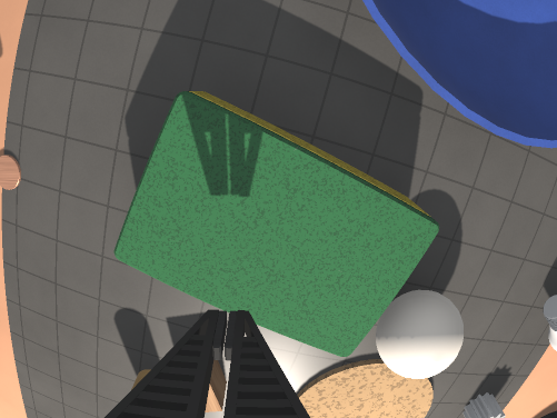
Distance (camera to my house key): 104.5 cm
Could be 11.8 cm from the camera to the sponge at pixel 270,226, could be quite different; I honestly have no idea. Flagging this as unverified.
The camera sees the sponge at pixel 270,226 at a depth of 12.4 cm.
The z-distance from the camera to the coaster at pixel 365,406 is 19.6 cm.
